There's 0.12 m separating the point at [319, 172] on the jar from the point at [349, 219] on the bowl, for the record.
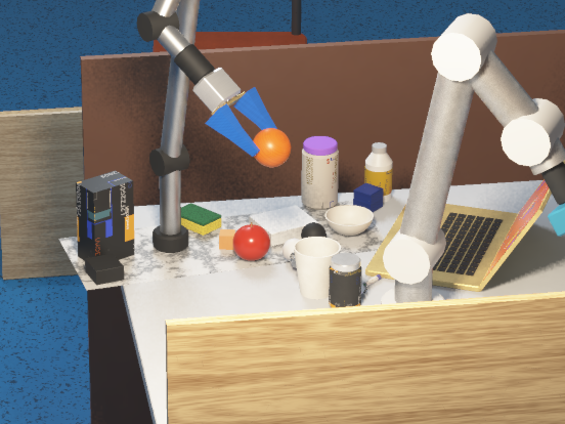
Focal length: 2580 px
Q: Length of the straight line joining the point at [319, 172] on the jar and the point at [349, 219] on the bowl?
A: 0.12 m
